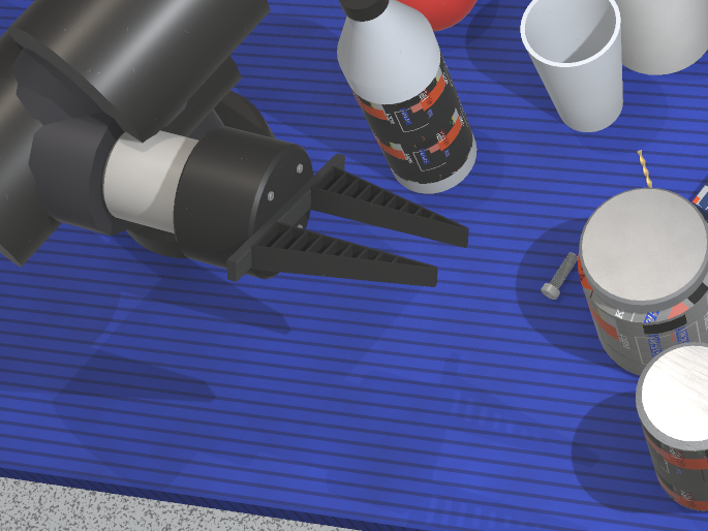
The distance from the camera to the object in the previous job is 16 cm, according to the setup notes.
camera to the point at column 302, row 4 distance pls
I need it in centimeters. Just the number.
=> 125.6
